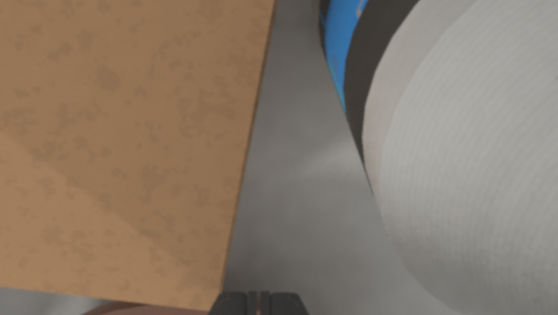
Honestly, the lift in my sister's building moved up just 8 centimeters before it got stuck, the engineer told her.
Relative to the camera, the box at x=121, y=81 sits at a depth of 10 centimeters.
